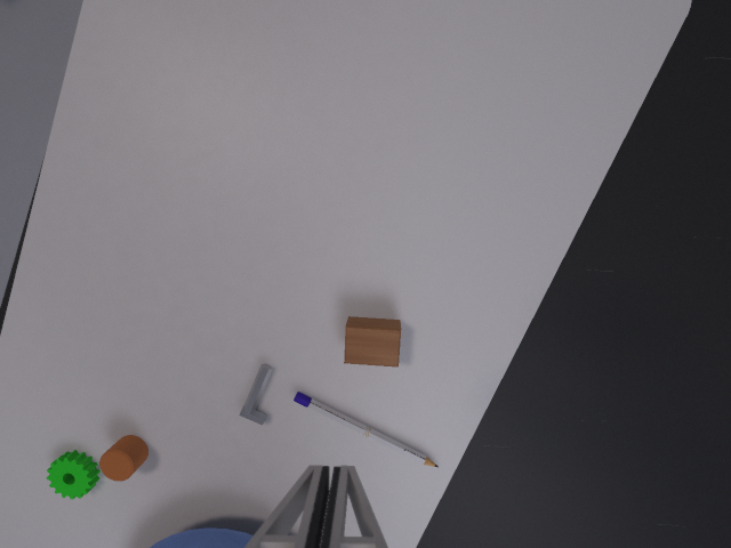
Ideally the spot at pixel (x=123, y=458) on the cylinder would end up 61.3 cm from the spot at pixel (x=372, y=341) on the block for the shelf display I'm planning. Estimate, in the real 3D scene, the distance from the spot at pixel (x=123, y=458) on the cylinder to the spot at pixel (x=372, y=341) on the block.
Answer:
Roughly 22 cm
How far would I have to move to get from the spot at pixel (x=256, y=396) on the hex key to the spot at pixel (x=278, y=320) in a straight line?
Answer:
Roughly 6.3 cm
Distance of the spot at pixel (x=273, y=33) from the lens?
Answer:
Roughly 28.6 cm
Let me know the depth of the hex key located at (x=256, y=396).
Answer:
Roughly 32.6 cm
